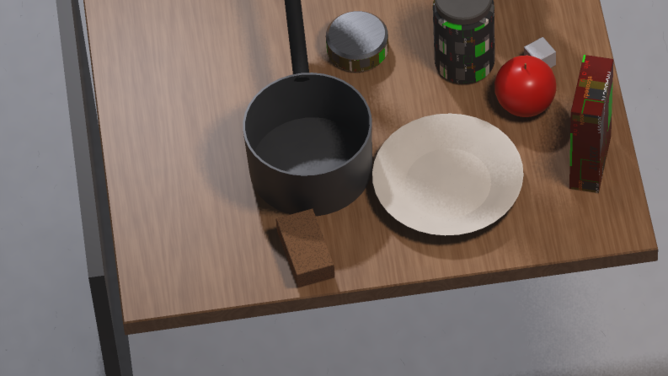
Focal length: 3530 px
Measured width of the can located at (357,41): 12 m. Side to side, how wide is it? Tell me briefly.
12 m can't be right. It looks like about 0.08 m.

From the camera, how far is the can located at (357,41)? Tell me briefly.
Somewhere near 4.79 m.

